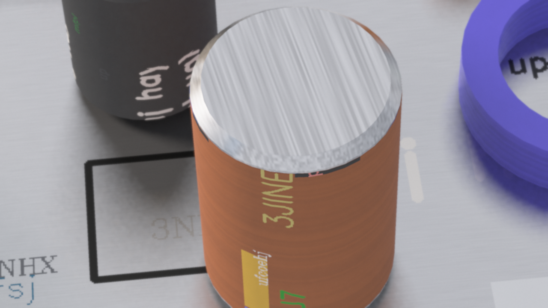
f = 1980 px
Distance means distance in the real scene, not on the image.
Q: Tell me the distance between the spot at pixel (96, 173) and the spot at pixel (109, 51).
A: ~0.054 metres.
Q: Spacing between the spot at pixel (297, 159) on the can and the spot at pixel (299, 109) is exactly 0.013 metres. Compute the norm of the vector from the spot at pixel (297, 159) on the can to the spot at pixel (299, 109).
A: 0.013 metres.
